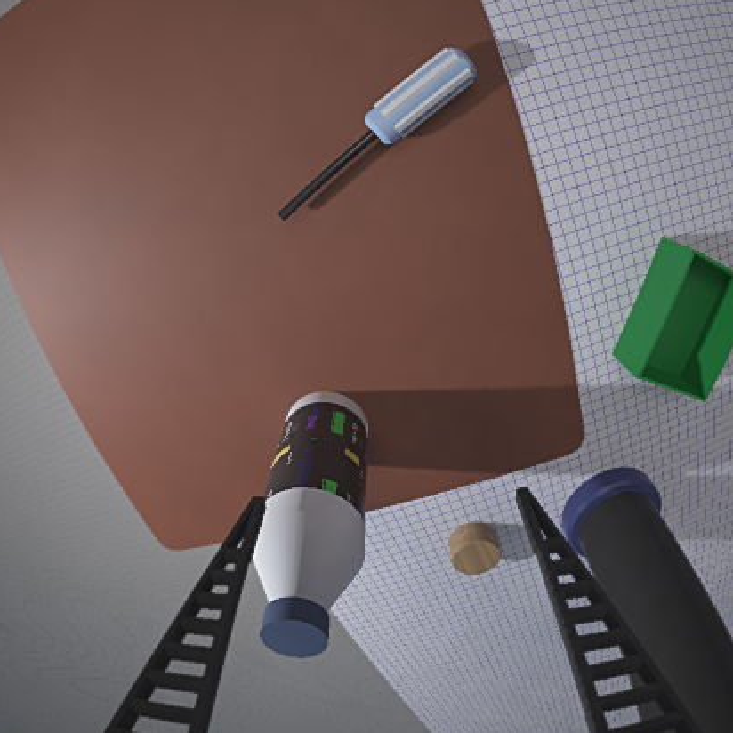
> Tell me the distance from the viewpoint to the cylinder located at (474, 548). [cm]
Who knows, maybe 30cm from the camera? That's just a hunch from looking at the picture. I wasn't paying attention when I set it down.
about 37.7cm
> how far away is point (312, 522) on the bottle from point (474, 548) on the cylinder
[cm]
about 19.8cm
